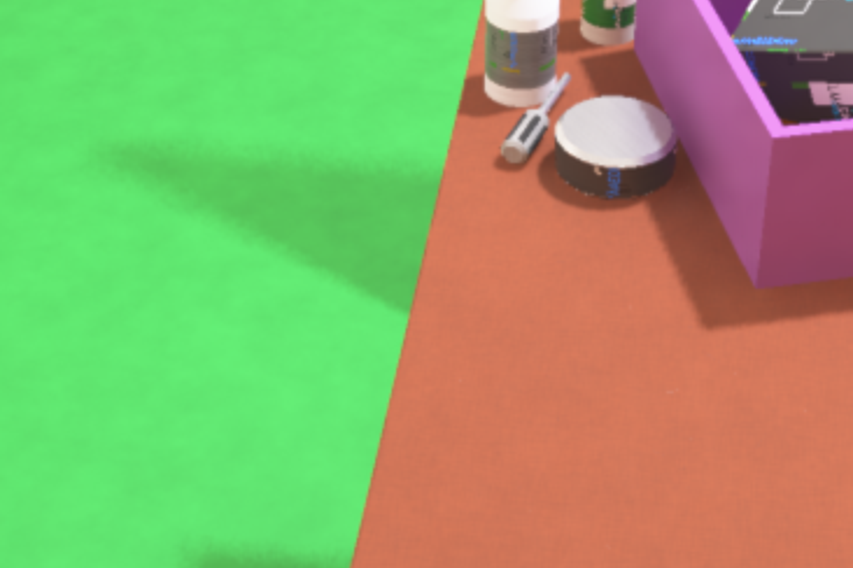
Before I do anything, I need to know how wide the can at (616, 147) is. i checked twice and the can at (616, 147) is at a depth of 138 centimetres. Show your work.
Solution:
Depth ≈ 138.0 cm (from the question)
Opposite edges: (555, 147), (674, 147)
Size in the image = 674 - 555 = 119 px
Focal length ≈ 2010 px
Physical size = depth * size in the image / focal length = 138.0 * 119 / 2010 = 8.2 cm
